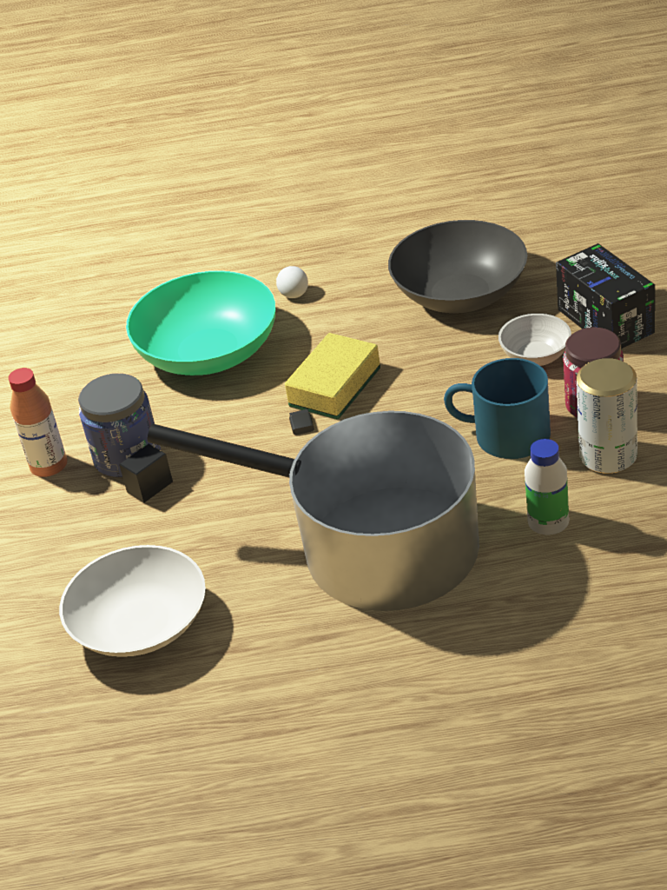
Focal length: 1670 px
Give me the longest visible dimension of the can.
close to 0.4 ft
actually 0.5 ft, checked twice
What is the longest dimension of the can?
It's 0.5 ft long.
